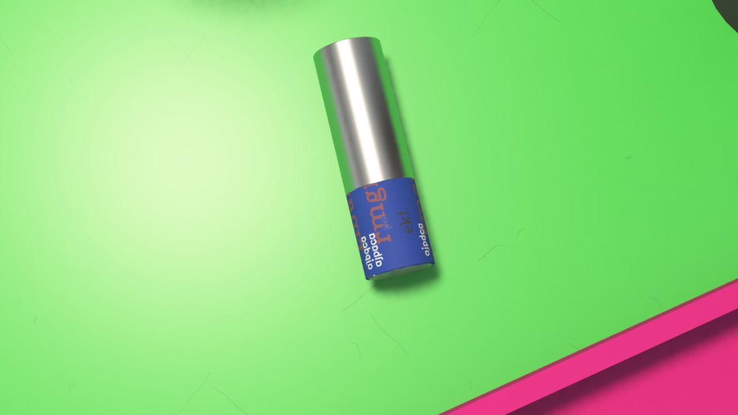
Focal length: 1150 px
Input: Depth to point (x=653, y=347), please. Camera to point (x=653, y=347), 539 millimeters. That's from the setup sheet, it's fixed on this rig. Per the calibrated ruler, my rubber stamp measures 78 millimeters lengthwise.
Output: 539 millimeters
